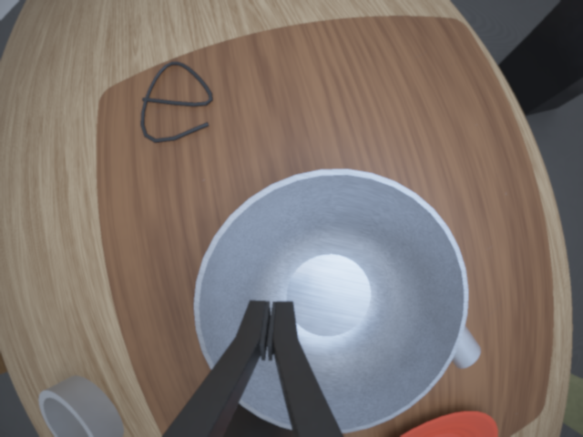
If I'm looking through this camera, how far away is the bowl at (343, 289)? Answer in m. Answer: 0.19 meters.
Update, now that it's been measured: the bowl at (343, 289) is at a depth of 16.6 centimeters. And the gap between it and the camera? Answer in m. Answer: 0.166 meters.
